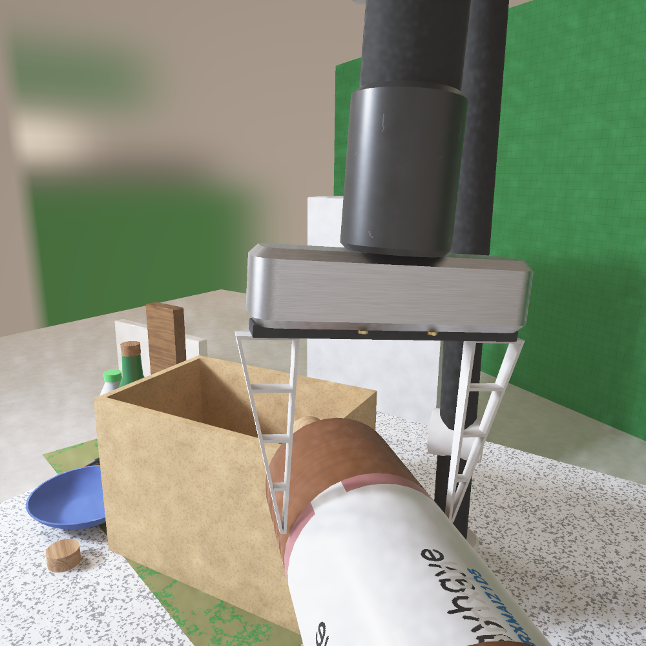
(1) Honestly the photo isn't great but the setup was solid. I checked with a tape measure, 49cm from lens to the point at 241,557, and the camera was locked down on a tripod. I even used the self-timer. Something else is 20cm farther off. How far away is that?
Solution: 69cm
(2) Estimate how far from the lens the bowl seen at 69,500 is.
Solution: 66.4cm
